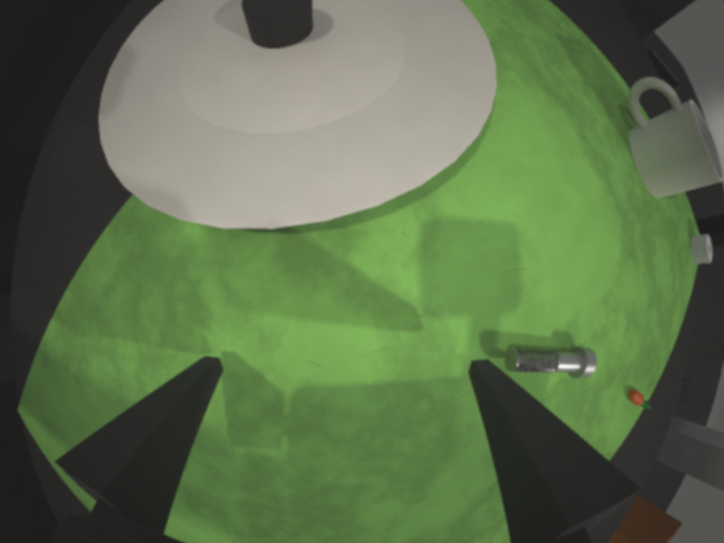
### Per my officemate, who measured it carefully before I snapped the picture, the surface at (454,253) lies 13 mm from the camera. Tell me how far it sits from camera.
That 13 mm doesn't fit this picture. I'd estimate 13 centimeters.

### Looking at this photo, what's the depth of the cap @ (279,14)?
Roughly 9.6 centimeters from the viewpoint.

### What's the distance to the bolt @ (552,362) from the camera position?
Maybe 11.8 centimeters.

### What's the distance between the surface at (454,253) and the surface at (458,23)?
Estimated: 14.6 centimeters.

